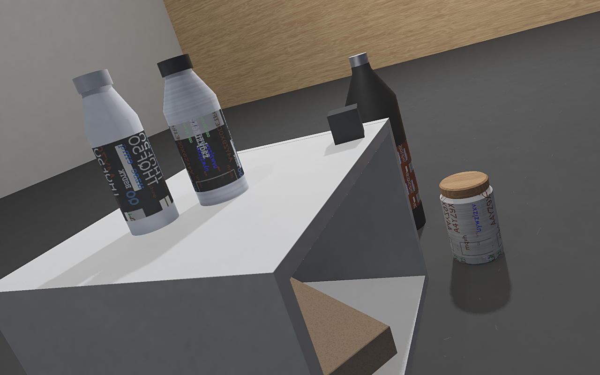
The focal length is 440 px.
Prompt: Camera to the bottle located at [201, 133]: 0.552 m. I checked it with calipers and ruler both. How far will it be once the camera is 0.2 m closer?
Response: 0.352 m

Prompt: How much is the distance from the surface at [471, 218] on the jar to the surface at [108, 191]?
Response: around 2.609 m

